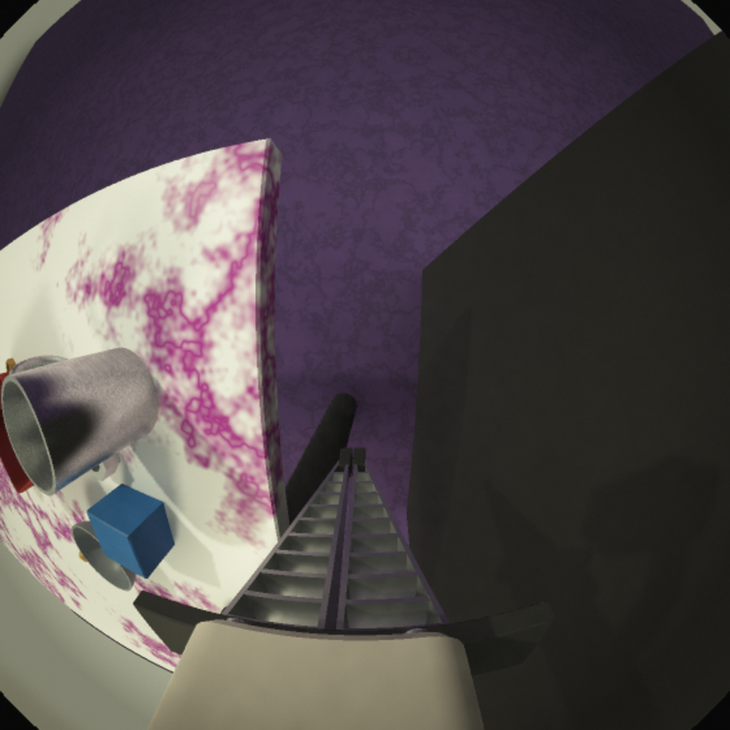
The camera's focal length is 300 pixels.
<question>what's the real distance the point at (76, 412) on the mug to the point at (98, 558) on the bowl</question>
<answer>~284 mm.</answer>
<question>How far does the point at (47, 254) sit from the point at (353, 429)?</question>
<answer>~977 mm.</answer>
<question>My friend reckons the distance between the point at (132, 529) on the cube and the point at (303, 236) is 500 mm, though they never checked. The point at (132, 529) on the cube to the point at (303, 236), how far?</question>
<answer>~943 mm.</answer>
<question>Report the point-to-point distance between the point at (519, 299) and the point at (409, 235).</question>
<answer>~753 mm.</answer>
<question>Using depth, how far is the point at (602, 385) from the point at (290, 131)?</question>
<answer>~1186 mm.</answer>
